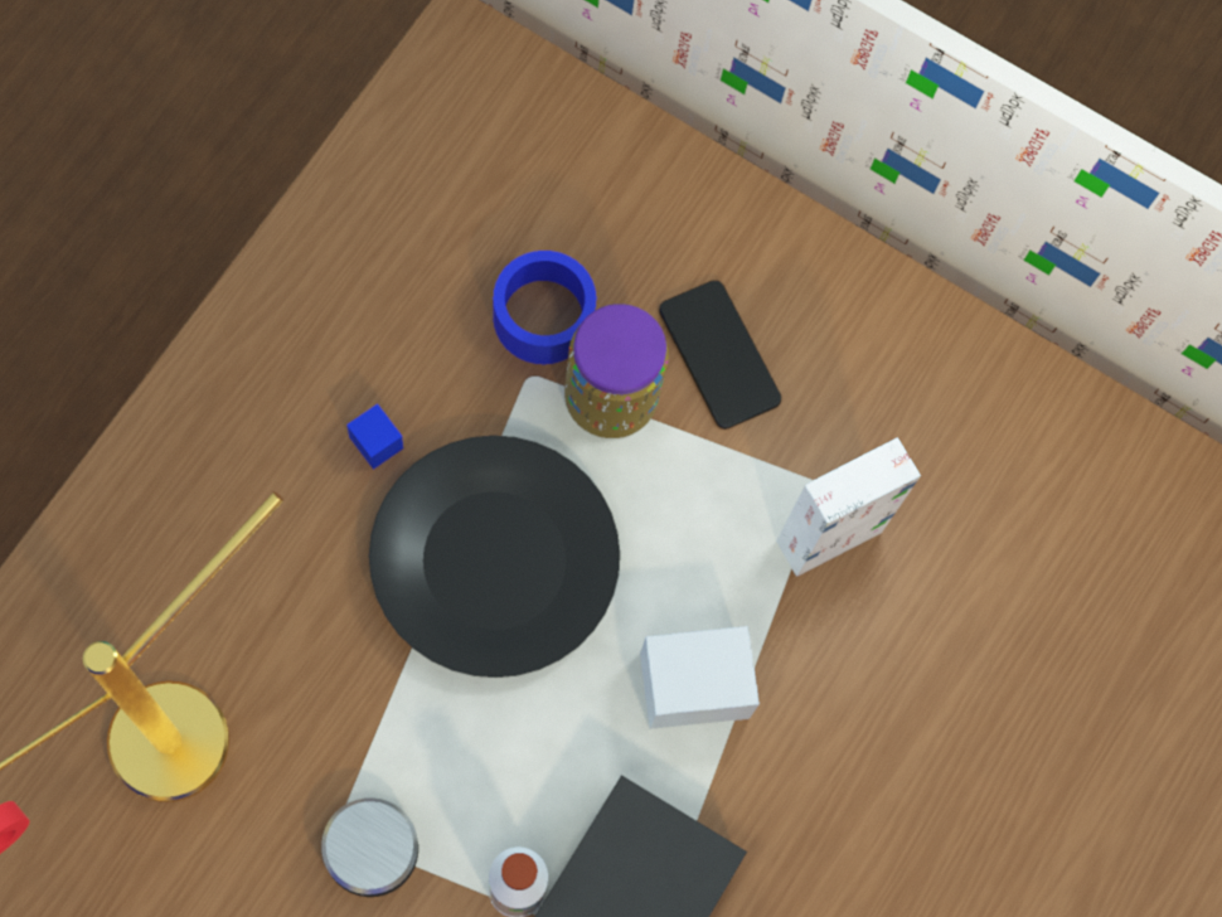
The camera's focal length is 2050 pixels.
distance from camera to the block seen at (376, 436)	1.9 m.
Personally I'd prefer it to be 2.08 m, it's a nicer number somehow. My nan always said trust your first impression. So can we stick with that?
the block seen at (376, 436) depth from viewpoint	1.9 m.
